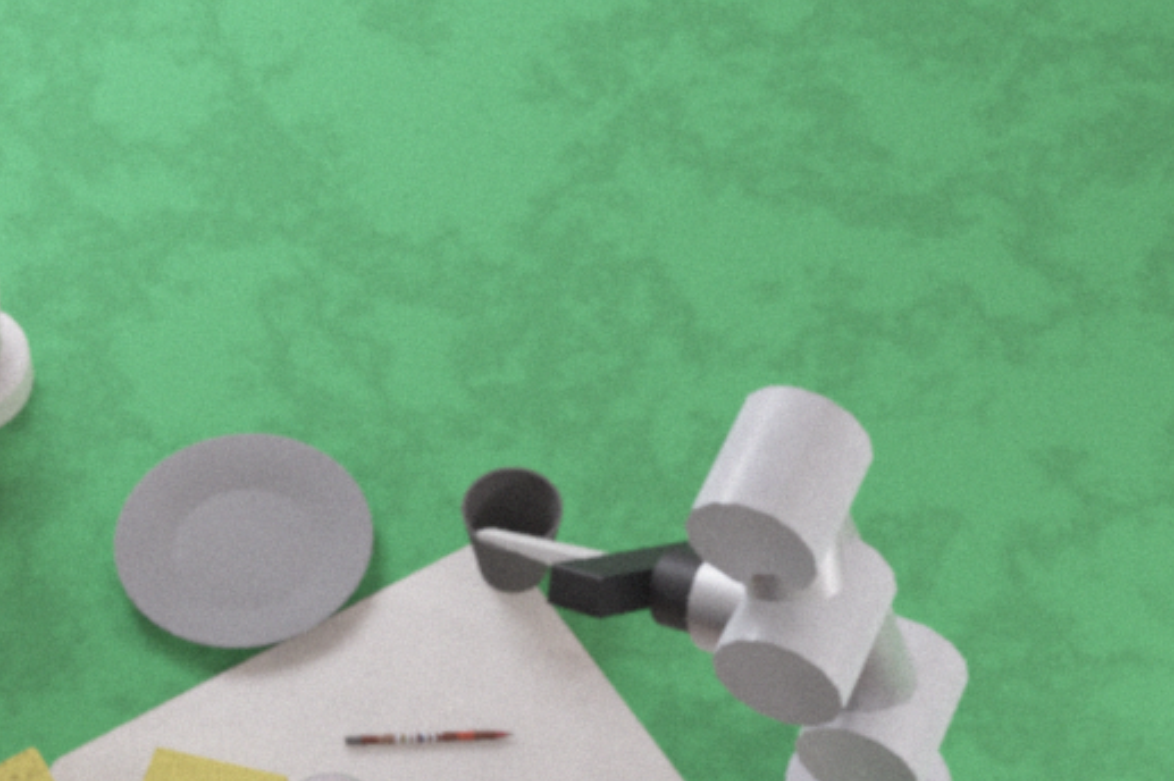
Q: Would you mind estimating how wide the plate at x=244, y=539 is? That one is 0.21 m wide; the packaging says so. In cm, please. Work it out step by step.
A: Physical size ≈ 21.0 cm (as stated)
No estimate is needed, so the answer is 21.0 cm.
